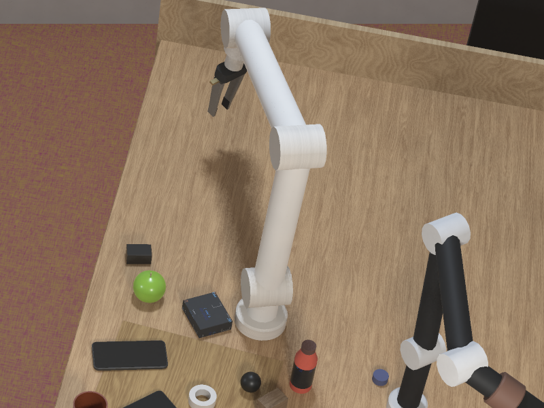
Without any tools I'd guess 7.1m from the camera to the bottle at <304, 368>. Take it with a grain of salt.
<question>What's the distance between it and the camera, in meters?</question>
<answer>3.56m</answer>
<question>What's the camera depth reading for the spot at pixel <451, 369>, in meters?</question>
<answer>3.09m</answer>
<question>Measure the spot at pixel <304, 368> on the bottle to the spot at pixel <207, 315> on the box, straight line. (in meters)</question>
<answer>0.26m</answer>
